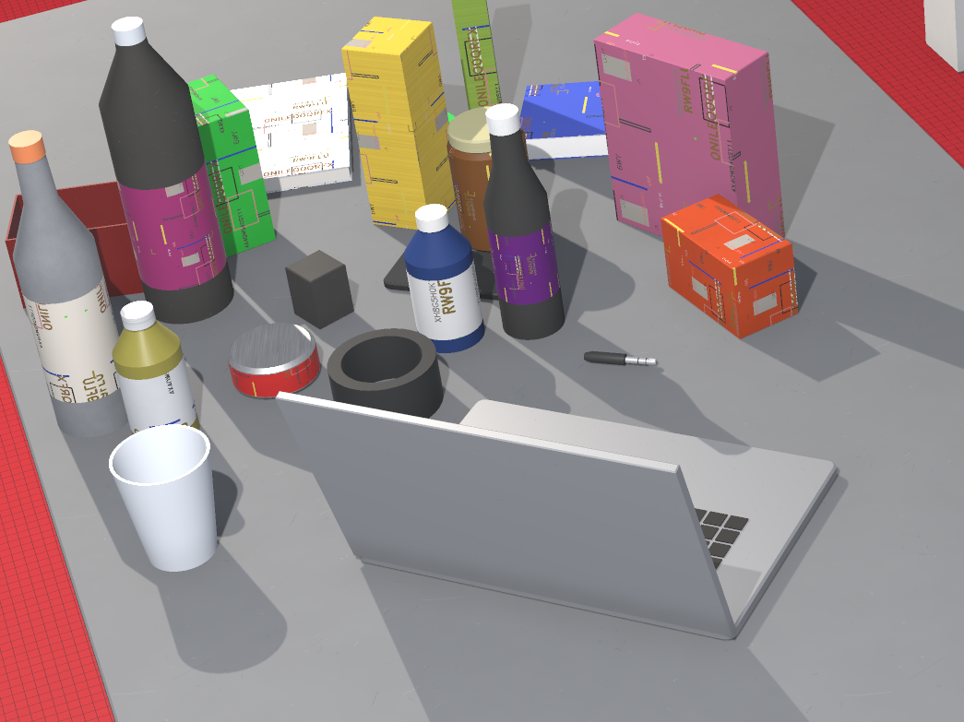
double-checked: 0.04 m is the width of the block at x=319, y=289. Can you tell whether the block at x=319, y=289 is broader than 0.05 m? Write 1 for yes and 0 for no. 0
